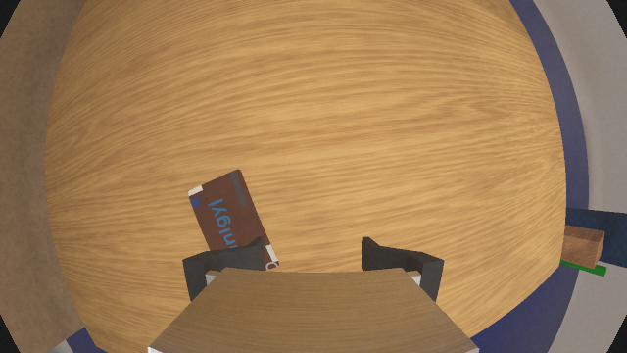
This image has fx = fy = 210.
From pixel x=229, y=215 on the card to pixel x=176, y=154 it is 2.9 inches.
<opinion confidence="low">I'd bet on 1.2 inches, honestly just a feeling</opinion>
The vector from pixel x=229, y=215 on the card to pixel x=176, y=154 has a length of 2.9 inches.
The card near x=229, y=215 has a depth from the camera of 6.4 inches.
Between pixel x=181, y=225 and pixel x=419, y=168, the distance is 8.5 inches.
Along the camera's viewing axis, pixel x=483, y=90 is 6.9 inches out.
